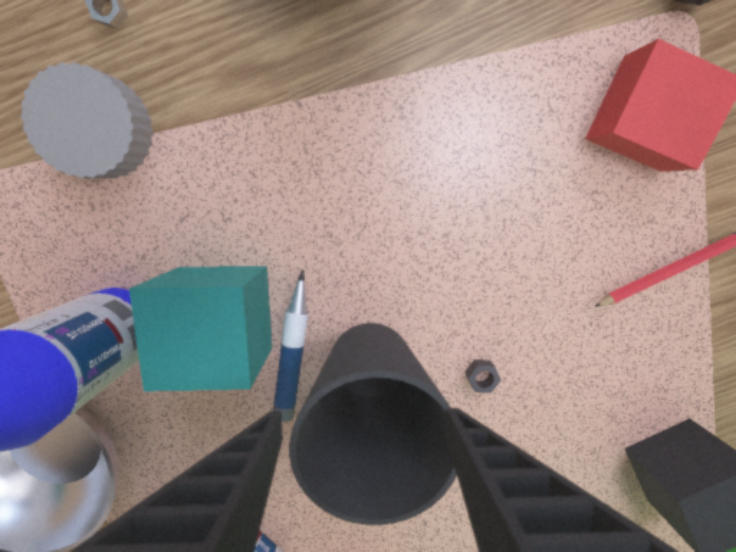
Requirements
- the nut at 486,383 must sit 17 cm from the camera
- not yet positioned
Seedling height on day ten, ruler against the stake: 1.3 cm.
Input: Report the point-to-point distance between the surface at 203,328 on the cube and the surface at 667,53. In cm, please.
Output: 27.8
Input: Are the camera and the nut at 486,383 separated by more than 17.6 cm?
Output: Yes.
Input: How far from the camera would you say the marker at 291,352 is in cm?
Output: 25.2
